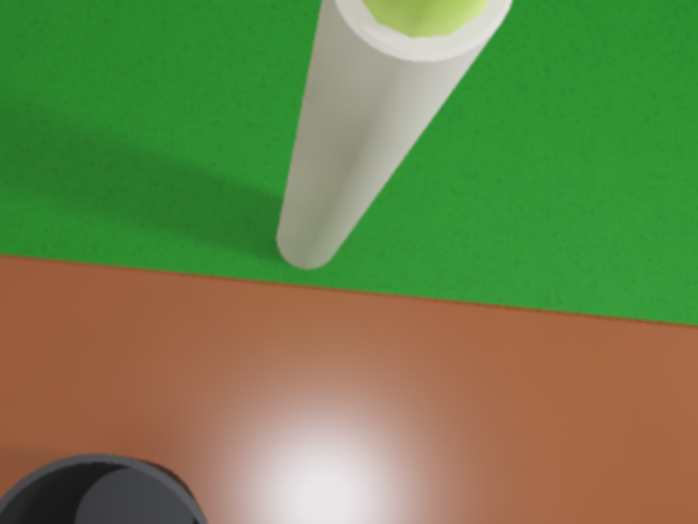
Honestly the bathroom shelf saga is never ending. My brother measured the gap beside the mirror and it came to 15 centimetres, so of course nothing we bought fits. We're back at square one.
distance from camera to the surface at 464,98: 139 centimetres
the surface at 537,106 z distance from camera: 140 centimetres
